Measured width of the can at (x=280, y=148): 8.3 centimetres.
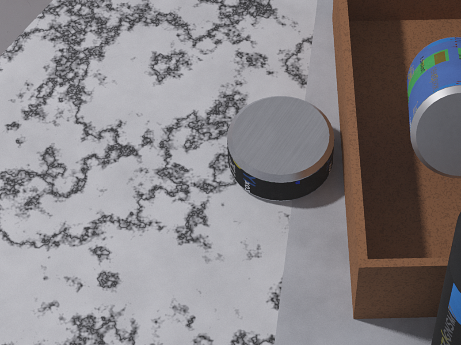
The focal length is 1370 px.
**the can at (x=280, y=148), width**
8.3 centimetres

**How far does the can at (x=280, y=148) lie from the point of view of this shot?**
107.5 centimetres

